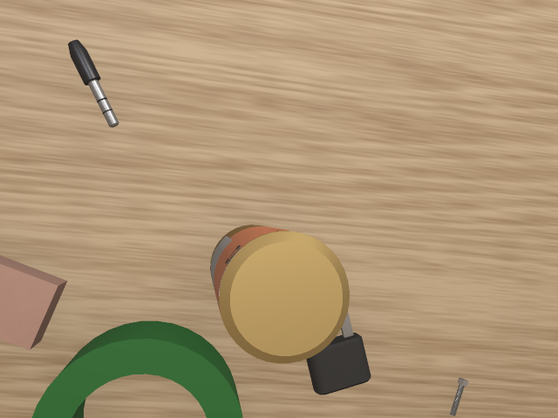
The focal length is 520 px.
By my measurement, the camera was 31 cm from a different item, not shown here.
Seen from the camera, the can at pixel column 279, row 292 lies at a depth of 20 cm.
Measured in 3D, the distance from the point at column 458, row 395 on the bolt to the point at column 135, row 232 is 24 cm.
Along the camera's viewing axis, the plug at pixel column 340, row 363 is 33 cm out.
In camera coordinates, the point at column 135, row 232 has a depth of 33 cm.
